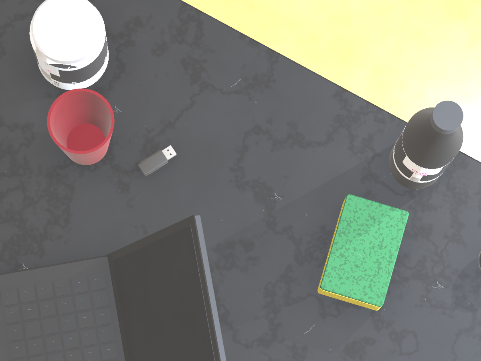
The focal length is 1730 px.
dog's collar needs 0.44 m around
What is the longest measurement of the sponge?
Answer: Probably 0.11 m.
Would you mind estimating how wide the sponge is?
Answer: Something like 0.07 m.
